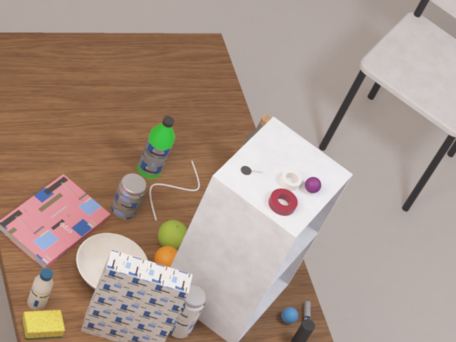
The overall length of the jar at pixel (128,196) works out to 0.13 m.
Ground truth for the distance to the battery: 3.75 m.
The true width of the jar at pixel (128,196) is 0.07 m.
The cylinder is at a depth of 3.63 m.
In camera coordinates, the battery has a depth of 3.75 m.
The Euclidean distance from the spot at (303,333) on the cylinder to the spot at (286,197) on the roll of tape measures 0.48 m.
